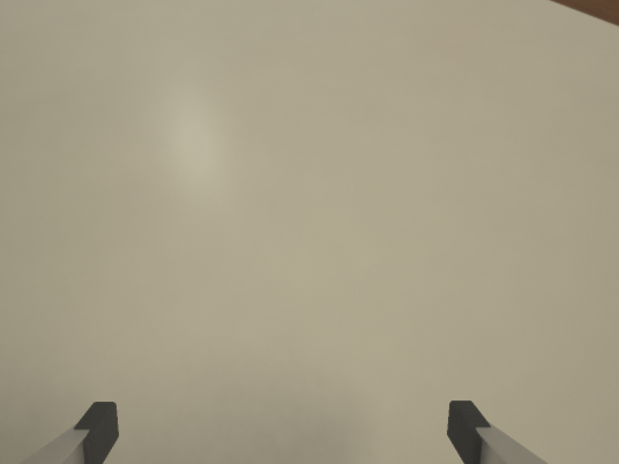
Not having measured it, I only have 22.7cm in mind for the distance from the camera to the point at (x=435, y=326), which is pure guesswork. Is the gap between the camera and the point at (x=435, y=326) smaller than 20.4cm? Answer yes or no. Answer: yes
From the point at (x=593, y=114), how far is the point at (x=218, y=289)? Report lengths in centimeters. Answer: 25.5cm
